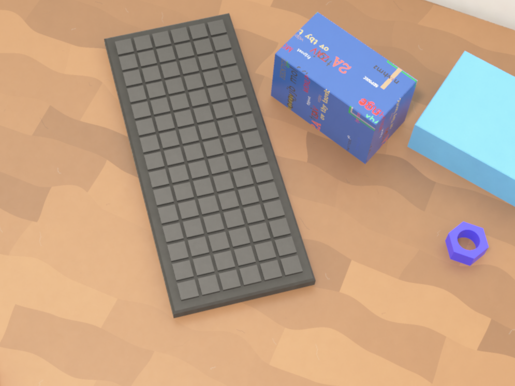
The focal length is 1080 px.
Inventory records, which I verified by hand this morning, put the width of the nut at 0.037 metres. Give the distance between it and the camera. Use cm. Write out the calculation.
True span = 3.7 cm (your figure)
Endpoints: (447, 237), (486, 250)
Span in the image = √((486 − 447)² + (250 − 237)²) = 41 px
Depth = focal length × true span ÷ span in the image = 1080 × 3.7 ÷ 41 = 97.5 cm
